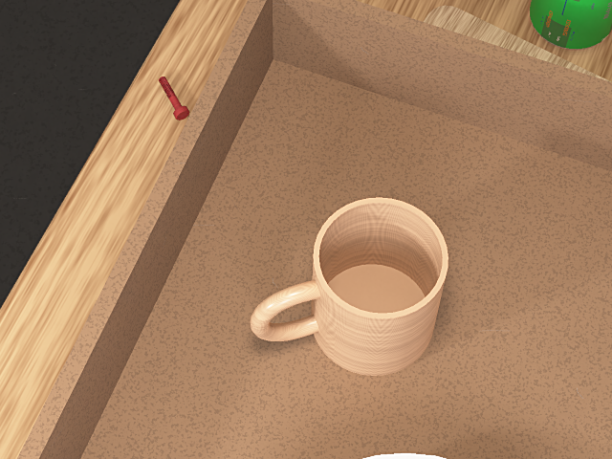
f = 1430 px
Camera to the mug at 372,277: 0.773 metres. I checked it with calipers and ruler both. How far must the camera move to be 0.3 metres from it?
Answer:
0.473 metres
